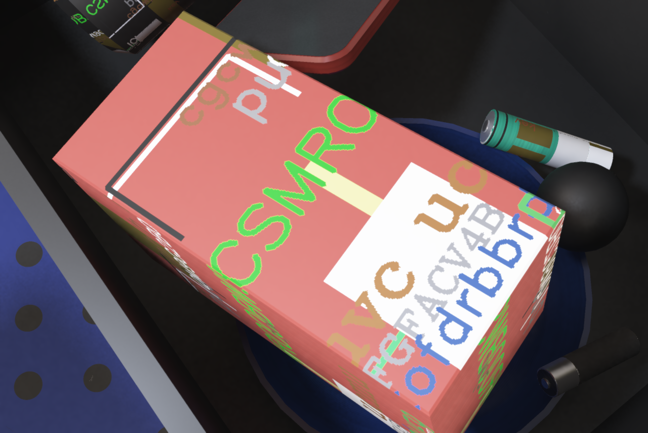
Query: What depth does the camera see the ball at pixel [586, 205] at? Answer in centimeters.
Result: 35.4
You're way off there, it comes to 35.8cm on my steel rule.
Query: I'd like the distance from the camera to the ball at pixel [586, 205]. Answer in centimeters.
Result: 35.8
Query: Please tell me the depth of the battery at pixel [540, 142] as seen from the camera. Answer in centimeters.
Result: 39.7
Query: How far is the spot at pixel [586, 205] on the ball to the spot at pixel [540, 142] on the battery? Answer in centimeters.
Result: 5.2
